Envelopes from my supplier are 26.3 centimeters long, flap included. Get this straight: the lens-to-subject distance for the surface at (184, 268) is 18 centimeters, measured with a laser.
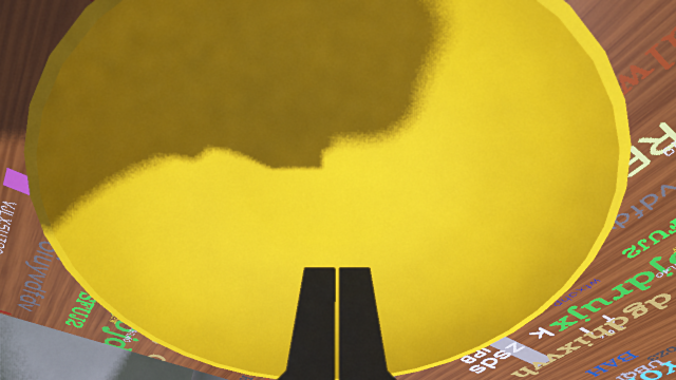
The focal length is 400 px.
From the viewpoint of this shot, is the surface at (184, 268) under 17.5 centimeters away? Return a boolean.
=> False
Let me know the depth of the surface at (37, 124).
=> The distance from the camera to the surface at (37, 124) is 10.8 centimeters.
